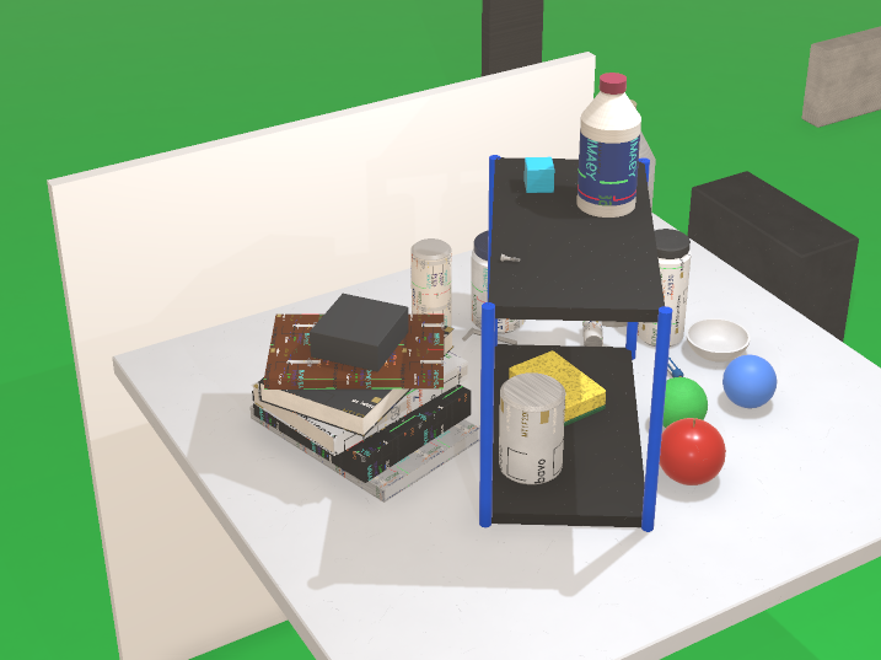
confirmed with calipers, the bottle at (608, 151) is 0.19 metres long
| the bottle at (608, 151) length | 0.19 metres |
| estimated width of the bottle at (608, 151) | 0.07 metres |
